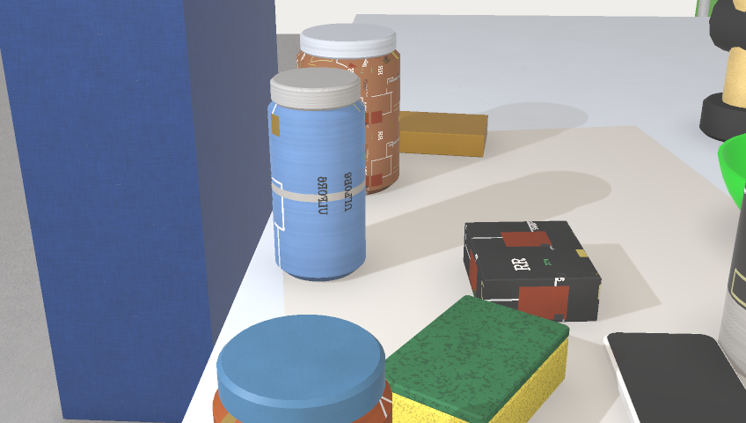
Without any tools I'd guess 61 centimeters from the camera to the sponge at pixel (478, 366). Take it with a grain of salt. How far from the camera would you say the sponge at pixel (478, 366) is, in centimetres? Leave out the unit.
44.8
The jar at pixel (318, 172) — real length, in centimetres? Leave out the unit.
14.7
